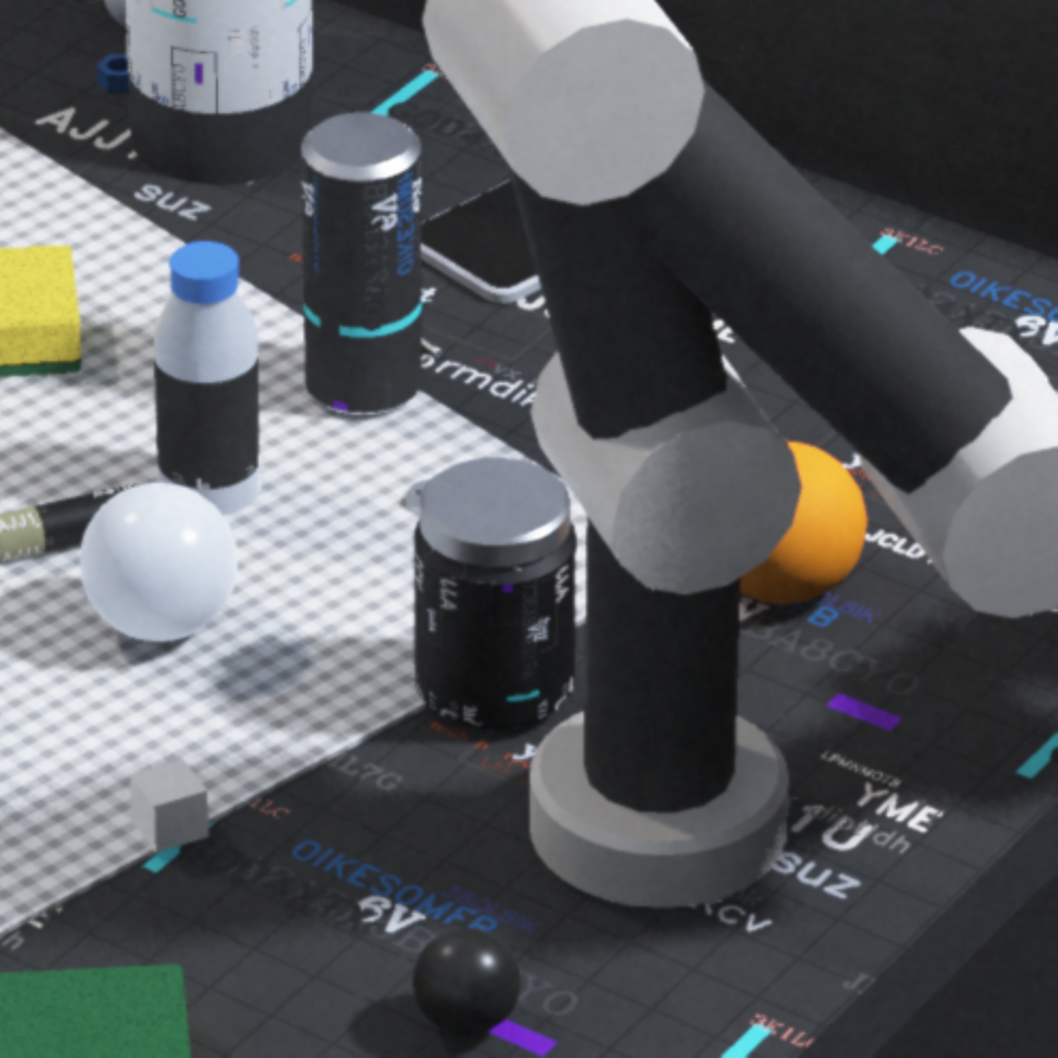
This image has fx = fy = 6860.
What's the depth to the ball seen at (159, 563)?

9.6 ft

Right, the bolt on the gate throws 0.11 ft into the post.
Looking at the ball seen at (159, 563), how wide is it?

0.2 ft

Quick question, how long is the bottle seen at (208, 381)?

0.4 ft

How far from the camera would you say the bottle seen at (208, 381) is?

9.8 ft

